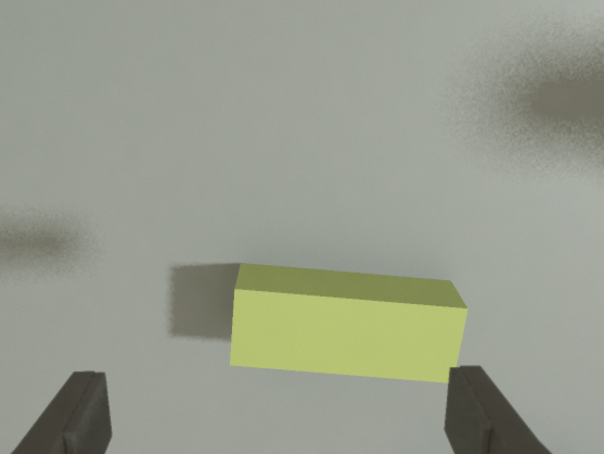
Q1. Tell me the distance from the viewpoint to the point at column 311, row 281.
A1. 20.9 centimetres

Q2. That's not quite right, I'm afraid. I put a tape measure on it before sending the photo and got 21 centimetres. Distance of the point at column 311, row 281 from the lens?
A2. 21 centimetres

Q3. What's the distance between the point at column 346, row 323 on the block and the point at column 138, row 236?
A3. 8 centimetres

